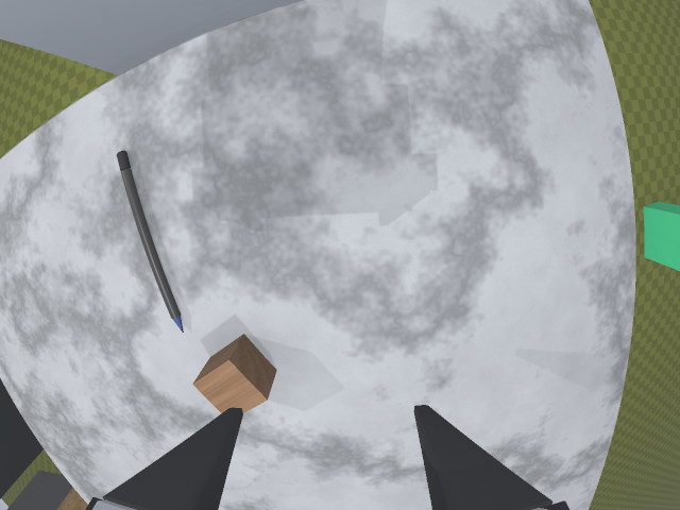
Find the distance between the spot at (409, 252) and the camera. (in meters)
0.215 metres.
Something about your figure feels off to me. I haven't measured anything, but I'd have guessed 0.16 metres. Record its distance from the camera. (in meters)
0.215 metres.
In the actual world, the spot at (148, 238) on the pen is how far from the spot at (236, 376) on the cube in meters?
0.107 metres.
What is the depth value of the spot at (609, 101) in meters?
0.186 metres.
